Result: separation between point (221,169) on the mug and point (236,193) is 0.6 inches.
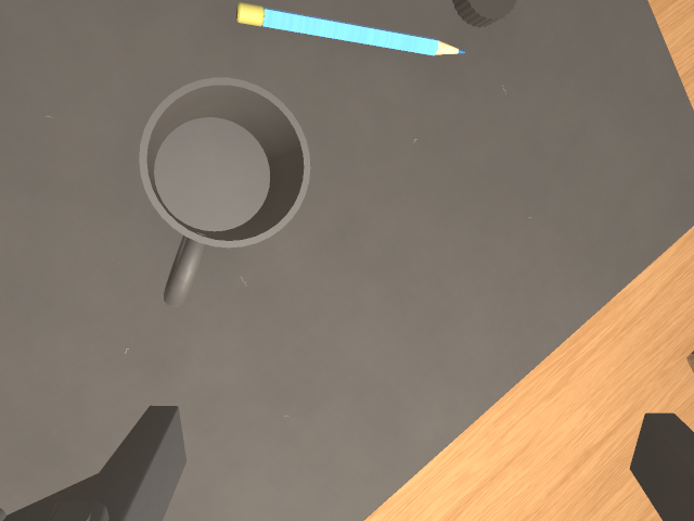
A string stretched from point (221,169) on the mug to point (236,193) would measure 0.6 inches.
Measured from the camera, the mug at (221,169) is 11.3 inches away.
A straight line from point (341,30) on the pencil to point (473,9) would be 3.3 inches long.
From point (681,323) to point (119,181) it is 64.1 inches.
